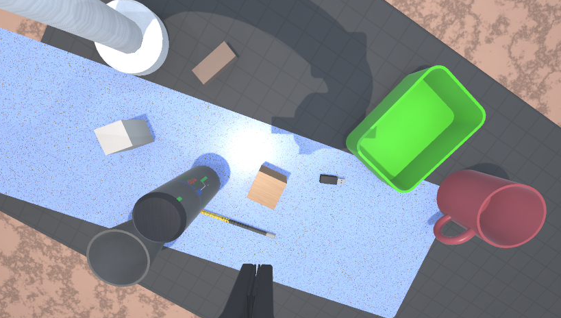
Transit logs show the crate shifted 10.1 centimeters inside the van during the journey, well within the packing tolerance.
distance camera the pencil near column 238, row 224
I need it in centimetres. 36.5
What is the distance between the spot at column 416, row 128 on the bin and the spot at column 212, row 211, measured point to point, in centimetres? 32.6
